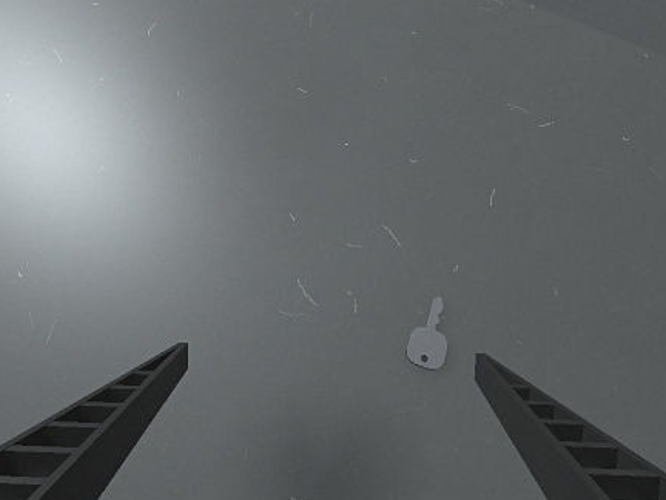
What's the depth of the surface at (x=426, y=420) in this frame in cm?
27.5
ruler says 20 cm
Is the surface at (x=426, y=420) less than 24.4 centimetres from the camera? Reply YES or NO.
YES.
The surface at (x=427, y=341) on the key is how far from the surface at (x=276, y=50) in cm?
17.6
